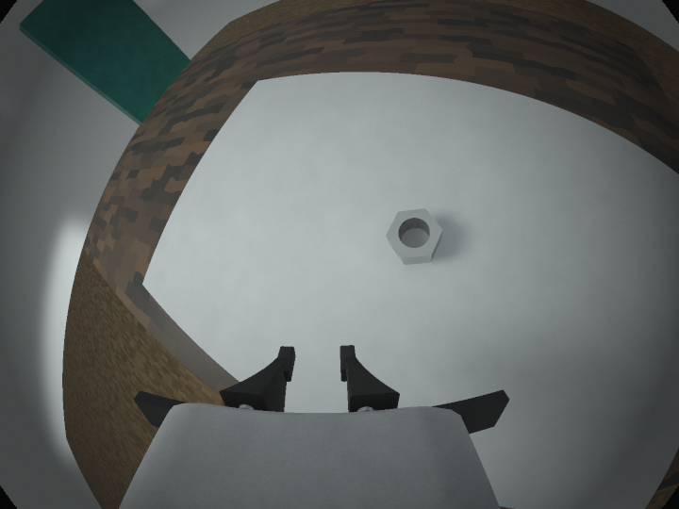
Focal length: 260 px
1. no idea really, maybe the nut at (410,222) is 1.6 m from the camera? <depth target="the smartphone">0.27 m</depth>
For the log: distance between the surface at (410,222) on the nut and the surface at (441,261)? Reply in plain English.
I'd say 0.033 m.
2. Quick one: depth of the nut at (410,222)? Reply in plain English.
Estimated at 0.166 m.
